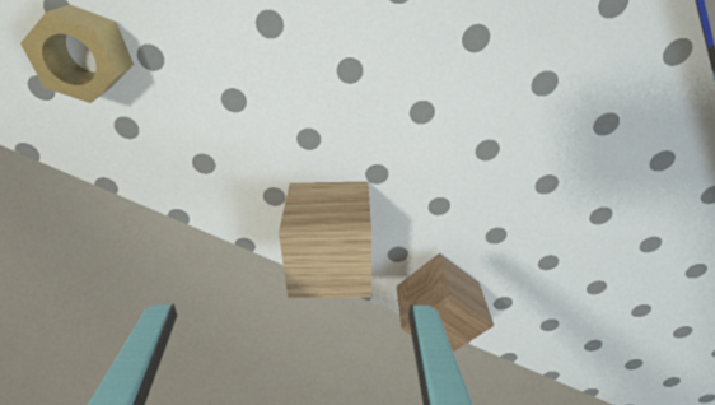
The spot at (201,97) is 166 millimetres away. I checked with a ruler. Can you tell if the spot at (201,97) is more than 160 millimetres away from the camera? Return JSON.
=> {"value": true}
